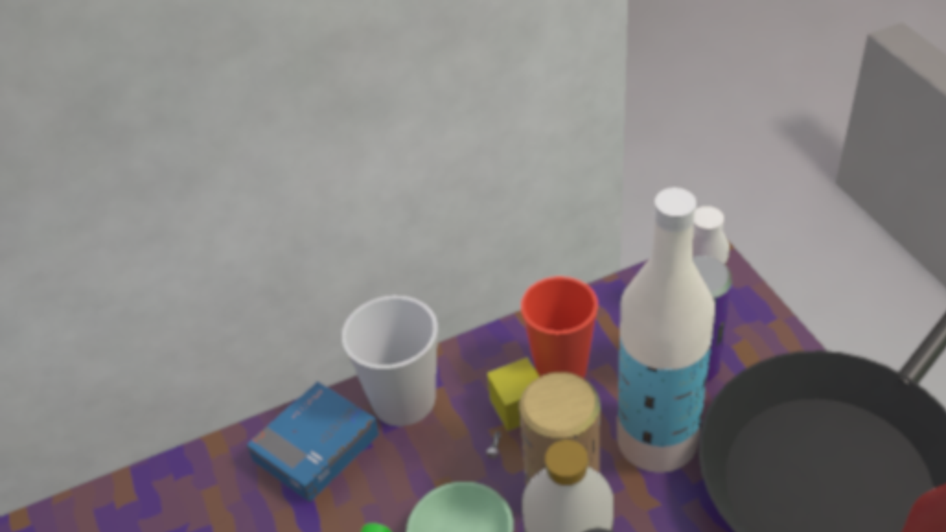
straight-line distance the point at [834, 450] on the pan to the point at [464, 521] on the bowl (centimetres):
34
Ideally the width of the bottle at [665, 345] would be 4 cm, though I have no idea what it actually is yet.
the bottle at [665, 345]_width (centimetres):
7
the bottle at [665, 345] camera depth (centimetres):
84
